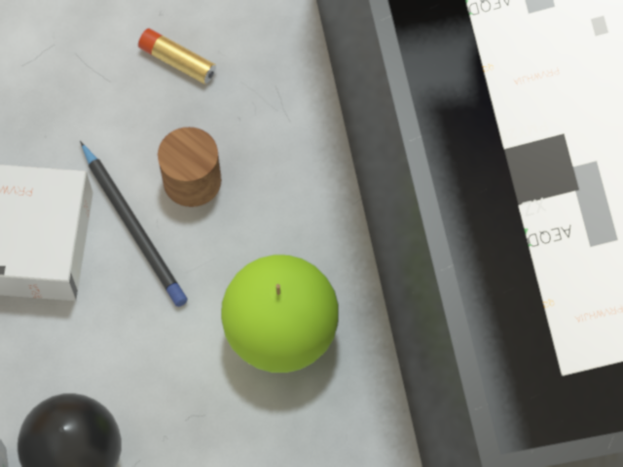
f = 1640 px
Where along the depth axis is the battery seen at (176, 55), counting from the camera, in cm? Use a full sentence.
Seen from the camera, the battery seen at (176, 55) lies at a depth of 101.5 centimeters.
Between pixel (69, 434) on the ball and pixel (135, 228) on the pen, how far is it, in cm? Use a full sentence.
The distance from pixel (135, 228) on the pen to pixel (69, 434) on the ball is 15.2 centimeters.
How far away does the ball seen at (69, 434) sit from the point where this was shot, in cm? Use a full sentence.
The range from the camera to the ball seen at (69, 434) is 87.1 centimeters.
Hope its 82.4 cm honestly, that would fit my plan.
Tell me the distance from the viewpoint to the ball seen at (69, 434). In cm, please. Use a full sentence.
Along the camera's viewing axis, the ball seen at (69, 434) is 87.1 centimeters out.
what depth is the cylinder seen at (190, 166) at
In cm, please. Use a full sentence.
The distance between the lens and the cylinder seen at (190, 166) is 95.8 centimeters.
